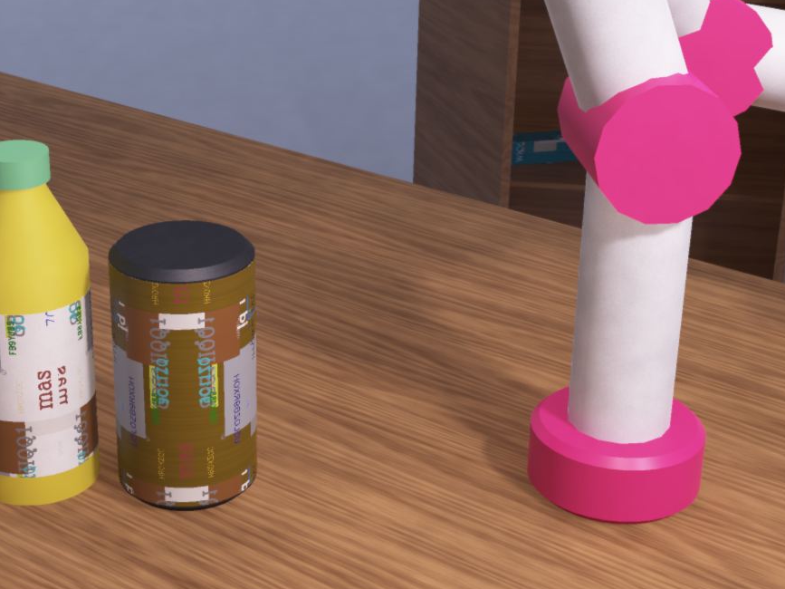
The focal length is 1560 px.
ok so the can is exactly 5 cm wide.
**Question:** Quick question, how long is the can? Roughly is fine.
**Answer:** 10 cm

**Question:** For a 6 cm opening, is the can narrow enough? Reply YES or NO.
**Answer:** YES

